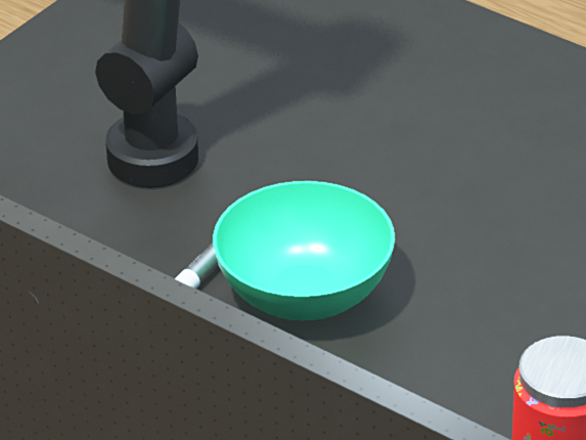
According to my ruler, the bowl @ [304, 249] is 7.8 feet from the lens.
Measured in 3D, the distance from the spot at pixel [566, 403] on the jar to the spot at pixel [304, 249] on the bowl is 1.2 feet.
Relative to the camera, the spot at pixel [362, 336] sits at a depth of 7.5 feet.
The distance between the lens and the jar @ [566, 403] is 6.8 feet.
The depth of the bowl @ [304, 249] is 7.8 feet.
